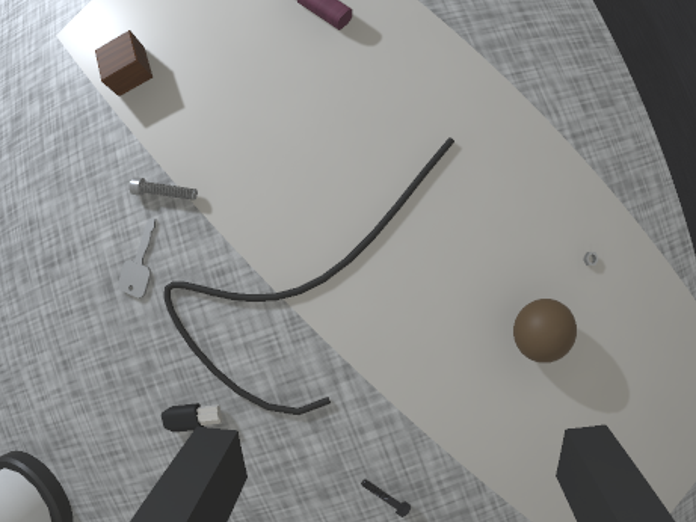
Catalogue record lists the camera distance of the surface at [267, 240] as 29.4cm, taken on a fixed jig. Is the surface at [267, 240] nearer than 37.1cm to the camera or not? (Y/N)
Y
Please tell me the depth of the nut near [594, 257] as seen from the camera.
28.9cm
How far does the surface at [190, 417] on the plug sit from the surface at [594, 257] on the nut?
30.5cm
